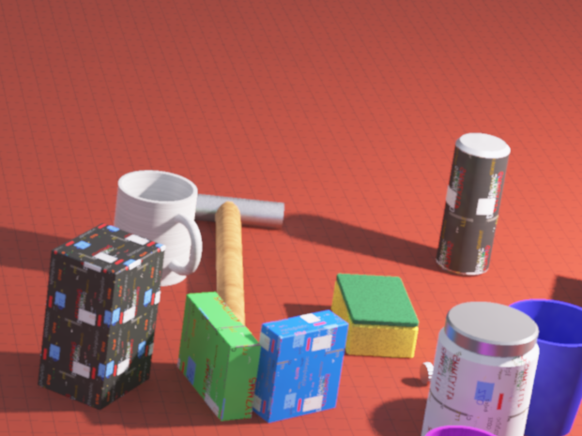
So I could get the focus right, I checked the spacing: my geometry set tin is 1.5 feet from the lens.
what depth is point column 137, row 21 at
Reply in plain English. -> Its depth is about 10.1 feet.
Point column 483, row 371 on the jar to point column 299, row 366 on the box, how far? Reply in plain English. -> Around 0.6 feet.
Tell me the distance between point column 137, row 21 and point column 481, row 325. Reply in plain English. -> It comes to 3.5 feet.
